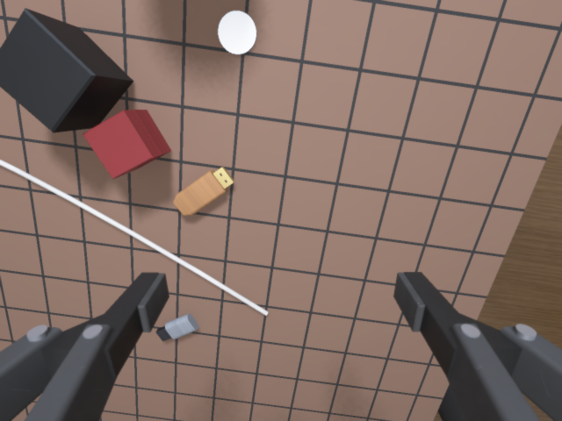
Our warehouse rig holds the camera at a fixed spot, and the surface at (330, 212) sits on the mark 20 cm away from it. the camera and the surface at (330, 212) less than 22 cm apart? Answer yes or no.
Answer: yes
